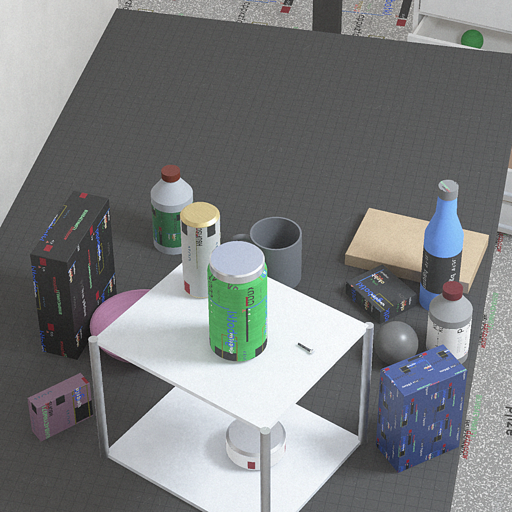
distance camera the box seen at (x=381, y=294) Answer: Its depth is about 254 cm.
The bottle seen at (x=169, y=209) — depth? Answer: Around 259 cm.
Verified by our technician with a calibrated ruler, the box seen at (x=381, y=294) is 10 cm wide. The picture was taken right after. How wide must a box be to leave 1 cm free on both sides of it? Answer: That comes to 12 cm.
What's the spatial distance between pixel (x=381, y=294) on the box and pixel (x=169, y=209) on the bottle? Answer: I get 40 cm.
